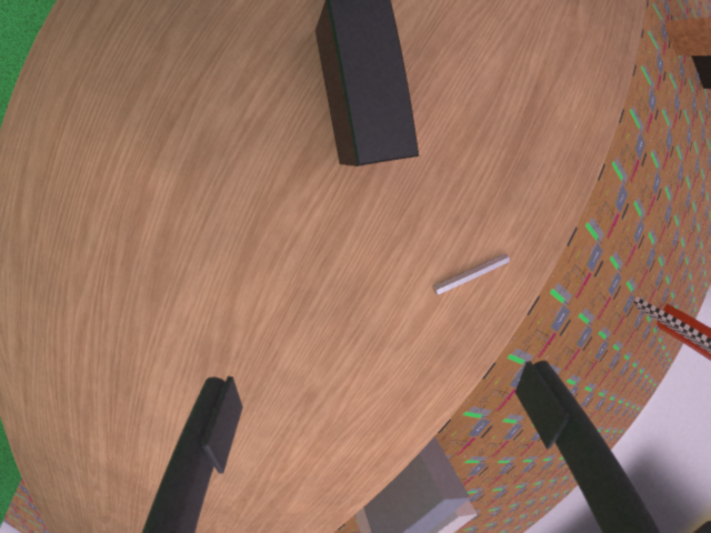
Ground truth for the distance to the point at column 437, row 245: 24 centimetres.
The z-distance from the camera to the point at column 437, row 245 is 24 centimetres.
